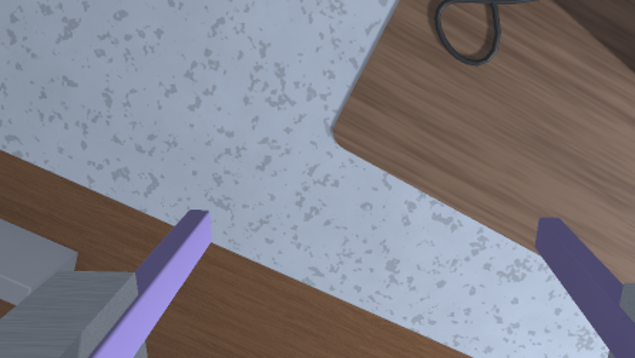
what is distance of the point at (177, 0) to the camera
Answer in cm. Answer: 41.1
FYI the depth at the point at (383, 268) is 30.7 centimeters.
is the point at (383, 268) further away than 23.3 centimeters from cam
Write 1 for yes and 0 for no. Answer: 1
